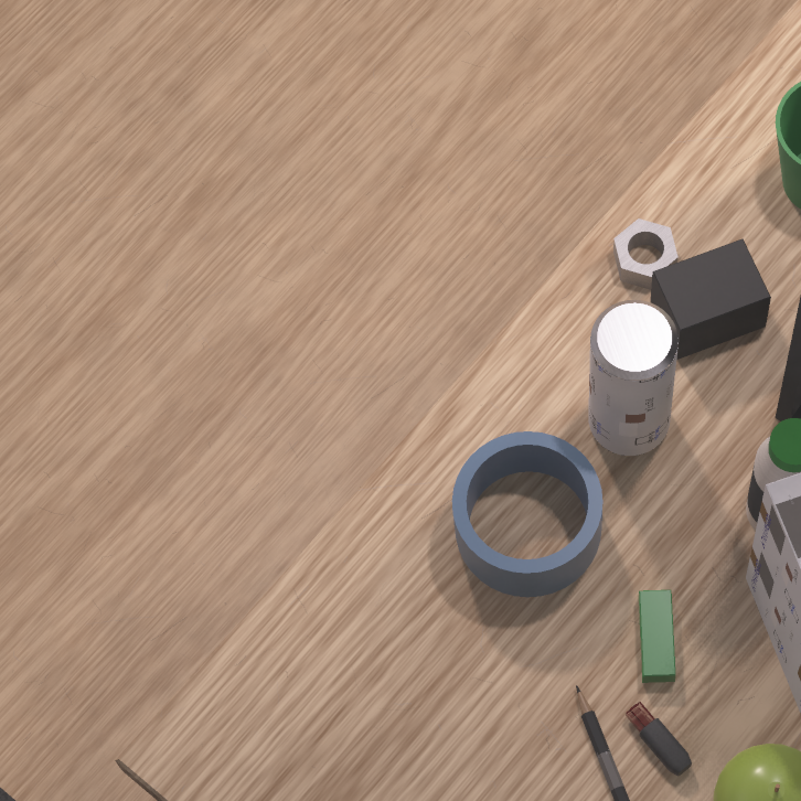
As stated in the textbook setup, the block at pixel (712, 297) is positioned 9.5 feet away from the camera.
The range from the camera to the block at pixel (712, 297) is 9.5 feet.
